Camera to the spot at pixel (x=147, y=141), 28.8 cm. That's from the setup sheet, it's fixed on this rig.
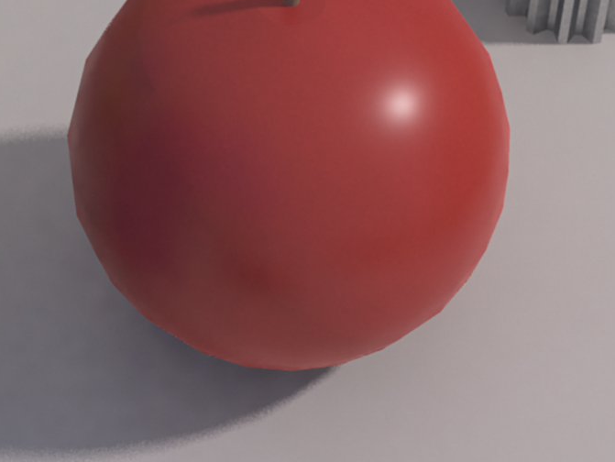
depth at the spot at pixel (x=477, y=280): 34.5 cm
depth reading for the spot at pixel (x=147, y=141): 28.8 cm
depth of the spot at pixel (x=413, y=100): 28.7 cm
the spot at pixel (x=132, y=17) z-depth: 30.1 cm
